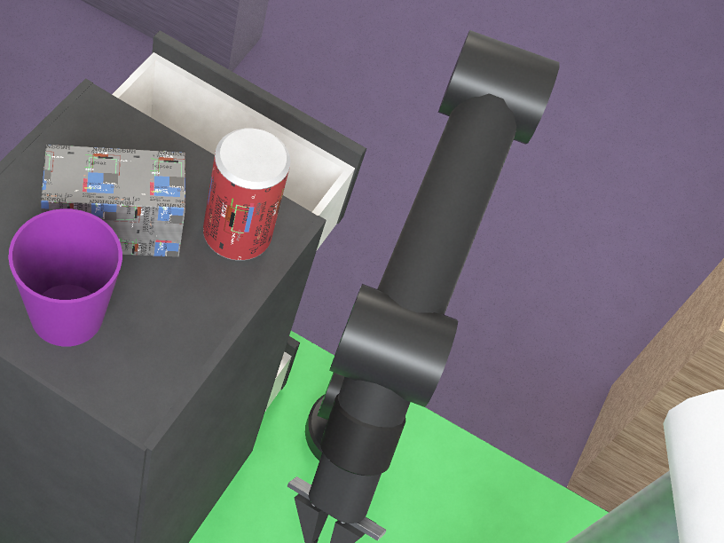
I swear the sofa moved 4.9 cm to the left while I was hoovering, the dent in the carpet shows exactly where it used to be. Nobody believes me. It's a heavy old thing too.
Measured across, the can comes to 6.4 cm.
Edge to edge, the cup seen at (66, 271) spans 9 cm.
